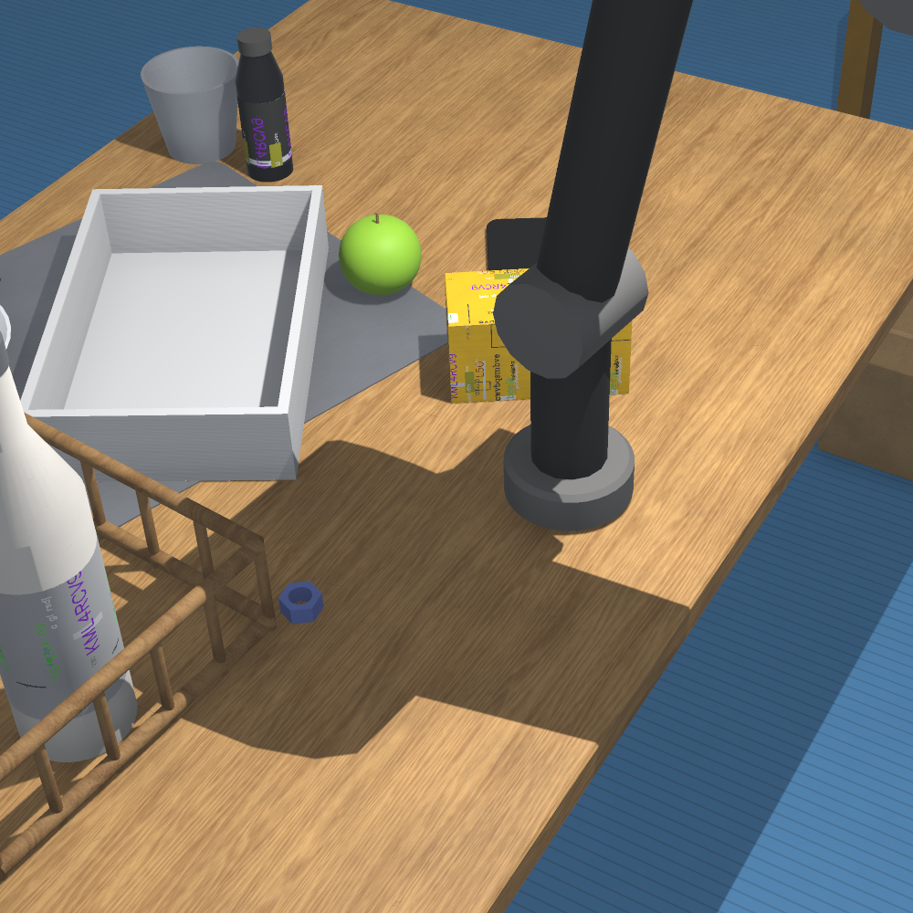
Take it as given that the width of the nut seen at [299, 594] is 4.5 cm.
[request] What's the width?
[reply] 4.5 cm
